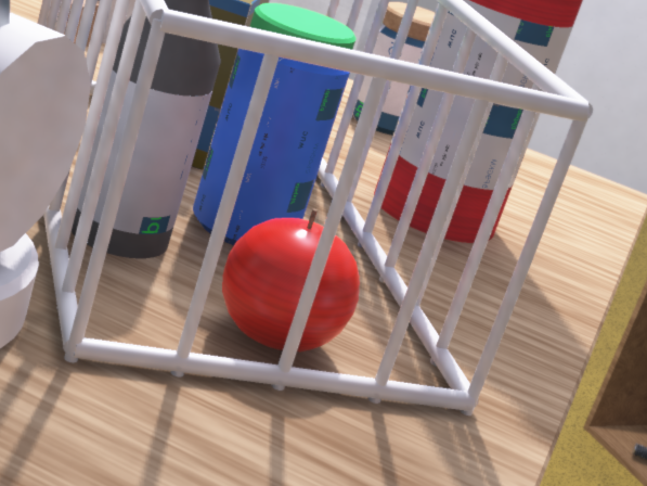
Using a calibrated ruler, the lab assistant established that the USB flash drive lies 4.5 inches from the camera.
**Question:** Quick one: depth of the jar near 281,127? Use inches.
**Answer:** 28.8 inches

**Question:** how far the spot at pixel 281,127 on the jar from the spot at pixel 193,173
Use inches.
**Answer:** 5.4 inches

